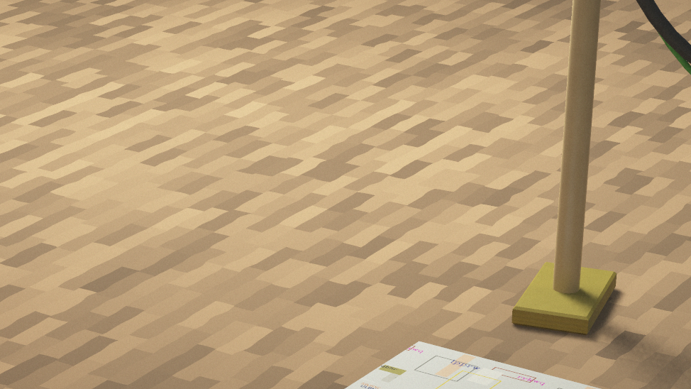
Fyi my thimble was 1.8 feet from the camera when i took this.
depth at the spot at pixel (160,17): 8.4 feet
